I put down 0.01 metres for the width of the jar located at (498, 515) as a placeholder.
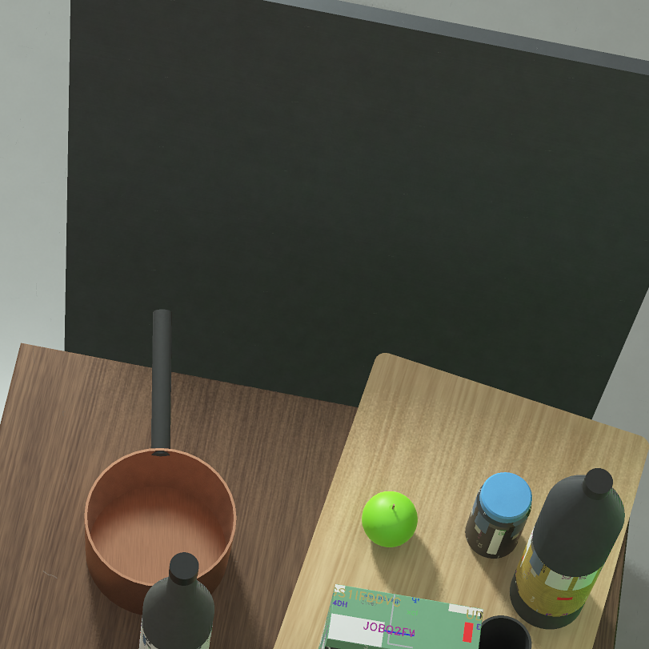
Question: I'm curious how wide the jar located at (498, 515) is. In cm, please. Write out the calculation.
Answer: Distance ≈ 285.8 cm
Endpoints: (473, 504), (524, 525)
Apparent size = √((524 − 473)² + (525 − 504)²) = 55 px
Focal length ≈ 2510 px
True size = distance × apparent size / focal length = 285.8 × 55 / 2510 = 6.3 cm
